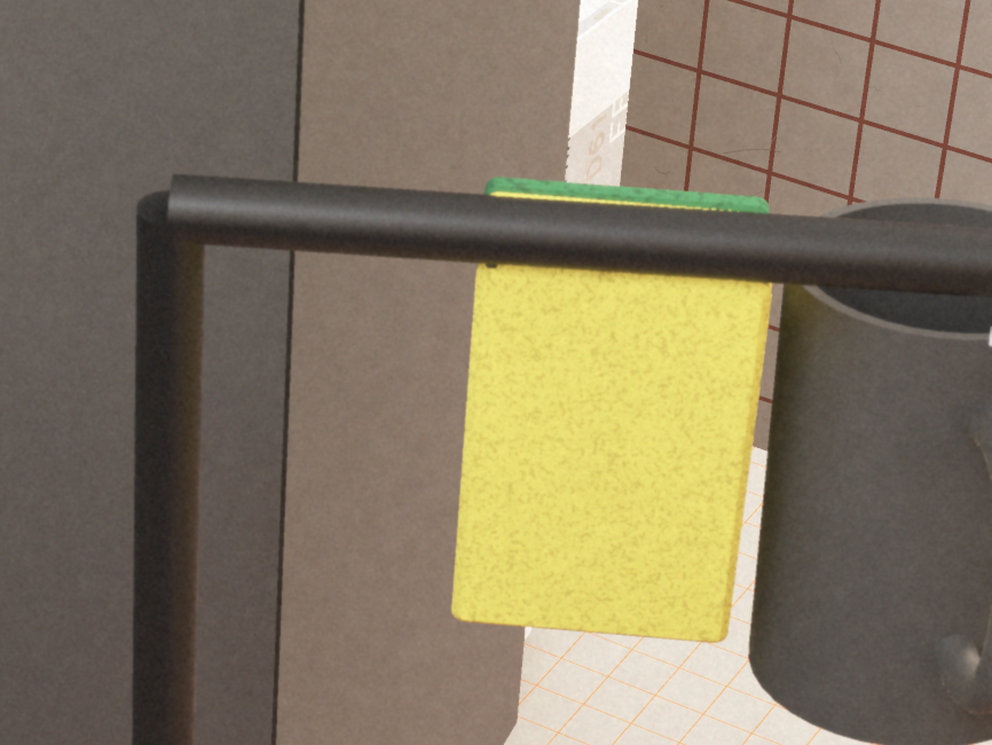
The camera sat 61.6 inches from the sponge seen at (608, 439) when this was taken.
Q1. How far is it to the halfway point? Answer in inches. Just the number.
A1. 30.8

